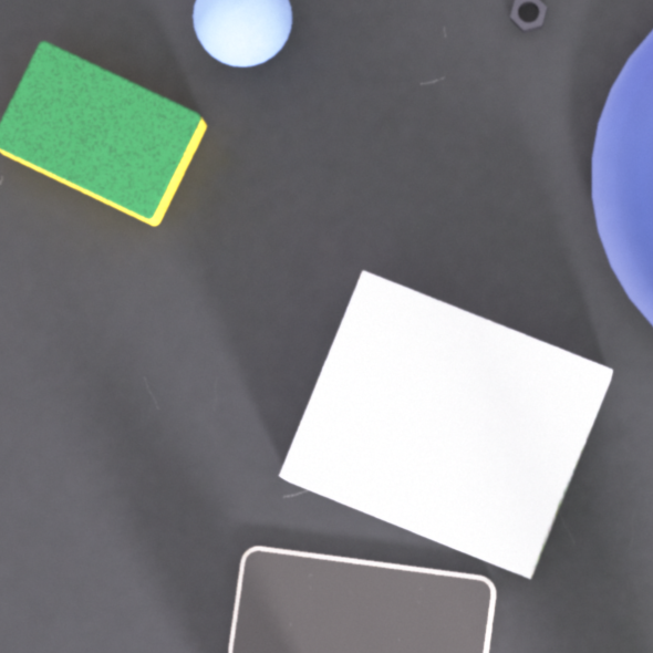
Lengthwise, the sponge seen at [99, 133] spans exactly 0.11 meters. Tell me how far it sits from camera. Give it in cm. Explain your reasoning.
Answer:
True span = 11.0 cm, as given
Opposite edges: (15, 92), (183, 172)
Apparent span = sqrt((183 - 15)^2 + (172 - 92)^2) = 186 px
Focal length ≈ 2960 px
Depth = focal length * true span / apparent span = 2960 * 11.0 / 186 = 175.1 cm
